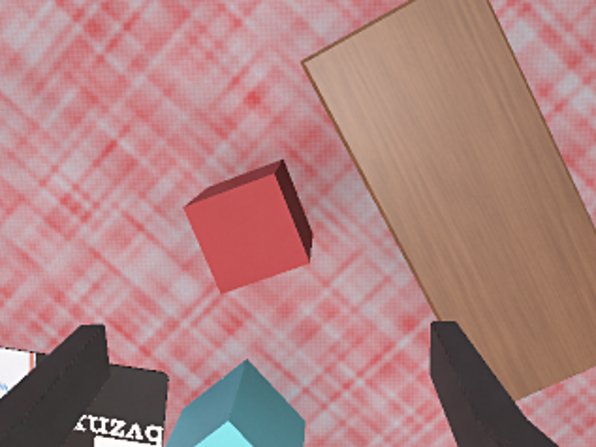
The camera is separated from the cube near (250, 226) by 13 cm.
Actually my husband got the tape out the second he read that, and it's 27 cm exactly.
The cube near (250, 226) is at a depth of 27 cm.
